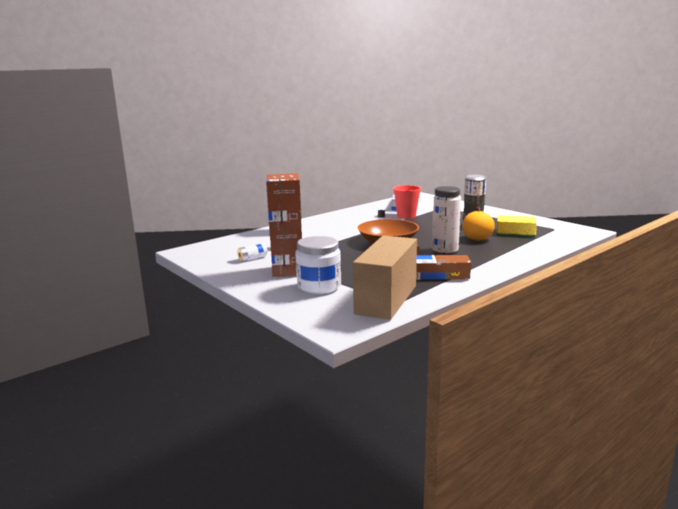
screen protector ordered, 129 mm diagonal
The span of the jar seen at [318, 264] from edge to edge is 83 mm.
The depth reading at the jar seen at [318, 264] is 1060 mm.
